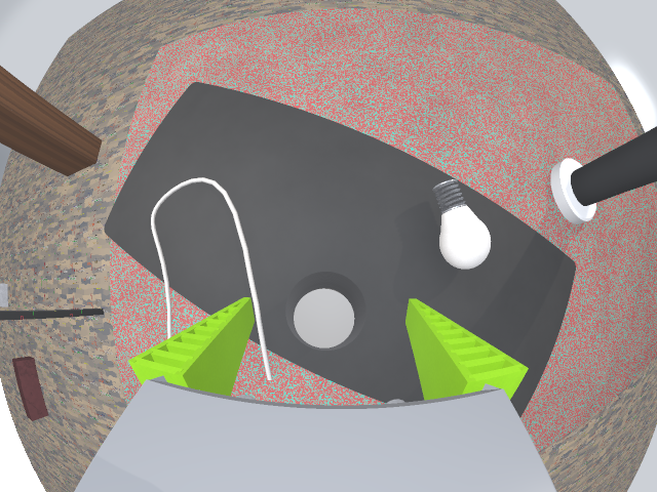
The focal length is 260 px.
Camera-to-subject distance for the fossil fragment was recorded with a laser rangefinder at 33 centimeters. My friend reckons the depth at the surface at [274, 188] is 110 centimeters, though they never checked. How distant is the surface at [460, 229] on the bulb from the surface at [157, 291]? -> 30 centimeters
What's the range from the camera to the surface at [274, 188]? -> 25 centimeters
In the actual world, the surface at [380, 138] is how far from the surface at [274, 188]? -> 12 centimeters
